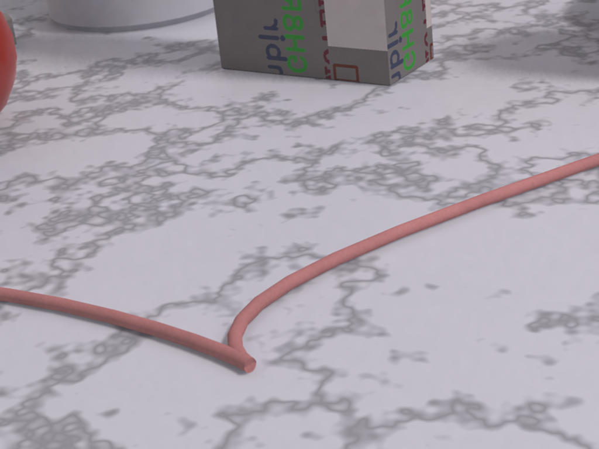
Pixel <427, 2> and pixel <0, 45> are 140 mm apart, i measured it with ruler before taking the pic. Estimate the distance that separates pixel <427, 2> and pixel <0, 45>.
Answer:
140 mm
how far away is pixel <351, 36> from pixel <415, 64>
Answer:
I get 25 mm.
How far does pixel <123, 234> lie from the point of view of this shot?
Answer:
337 mm.
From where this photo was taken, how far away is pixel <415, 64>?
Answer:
It's 437 mm away.
